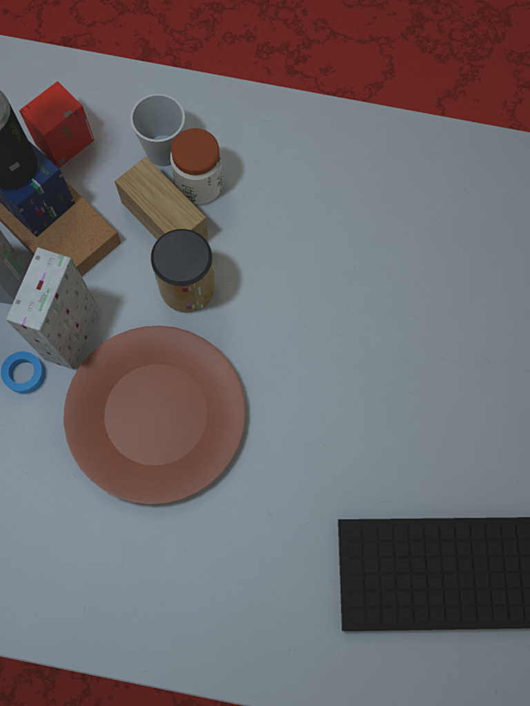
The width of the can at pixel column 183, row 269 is 7 centimetres.
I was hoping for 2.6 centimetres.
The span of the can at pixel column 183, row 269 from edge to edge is 7 centimetres.
